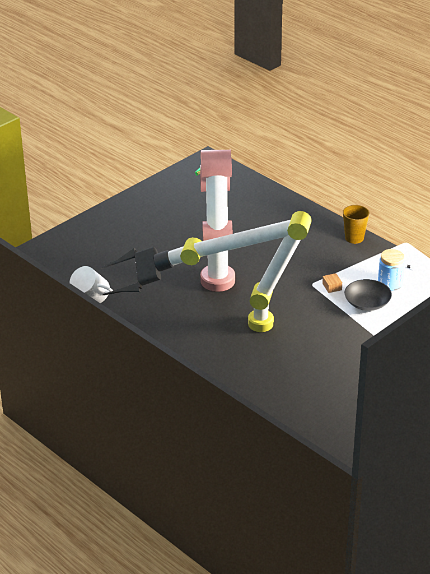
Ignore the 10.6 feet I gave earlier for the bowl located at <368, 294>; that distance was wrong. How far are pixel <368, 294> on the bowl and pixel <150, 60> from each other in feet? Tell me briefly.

I'd say 9.7 feet.

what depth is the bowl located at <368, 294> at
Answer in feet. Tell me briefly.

The depth is 14.3 feet.

